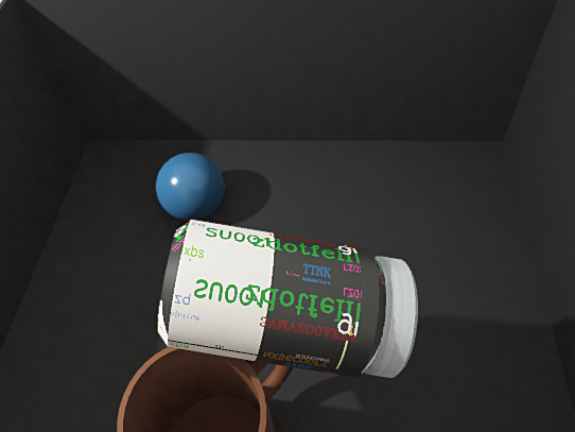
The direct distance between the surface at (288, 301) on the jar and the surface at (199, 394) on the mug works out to 0.138 m.
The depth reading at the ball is 0.397 m.
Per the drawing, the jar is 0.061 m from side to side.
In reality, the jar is 0.061 m wide.
